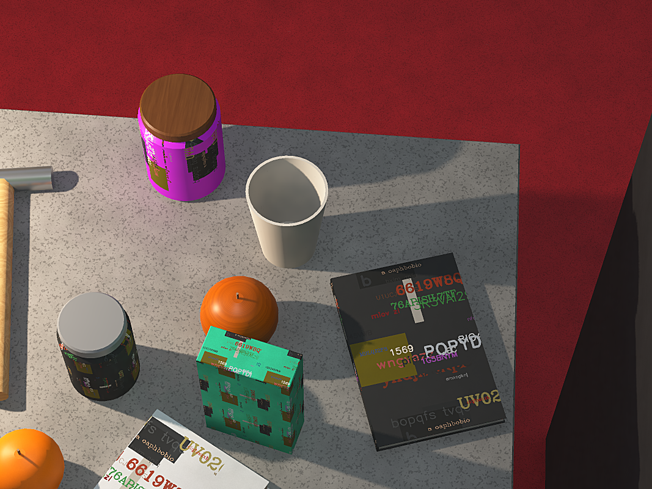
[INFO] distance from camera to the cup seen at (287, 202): 5.6 ft
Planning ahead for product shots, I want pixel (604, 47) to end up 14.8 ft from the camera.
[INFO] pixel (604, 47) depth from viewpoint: 9.7 ft
